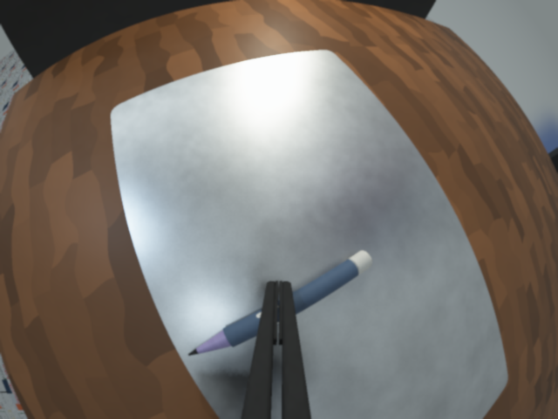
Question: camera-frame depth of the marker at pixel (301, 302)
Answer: 4.8 inches

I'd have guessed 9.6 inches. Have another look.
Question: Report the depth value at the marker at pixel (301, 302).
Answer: 4.8 inches

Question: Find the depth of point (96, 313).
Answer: 4.4 inches

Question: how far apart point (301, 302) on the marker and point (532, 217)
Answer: 15.7 inches

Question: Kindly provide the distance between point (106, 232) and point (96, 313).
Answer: 2.3 inches

